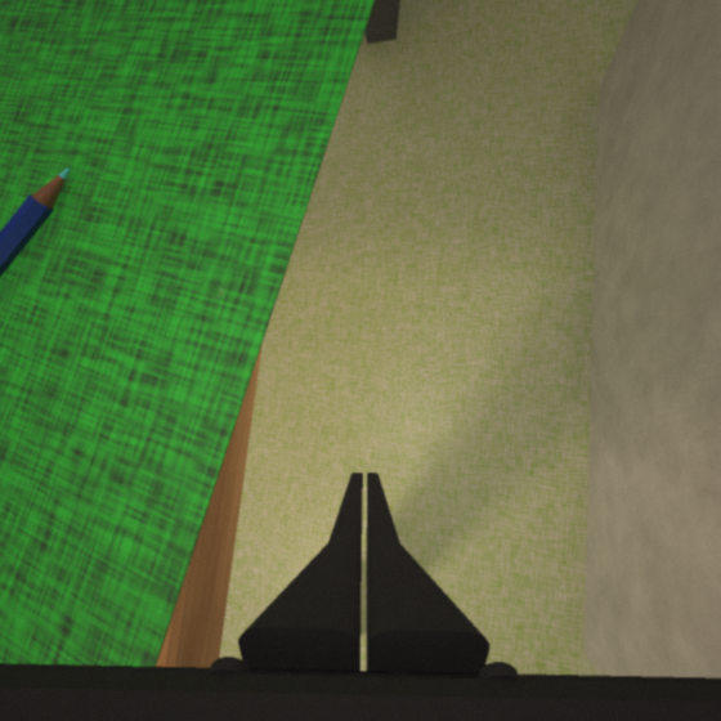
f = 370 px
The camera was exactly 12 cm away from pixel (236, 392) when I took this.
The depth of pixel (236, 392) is 12 cm.
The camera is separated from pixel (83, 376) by 13.6 cm.
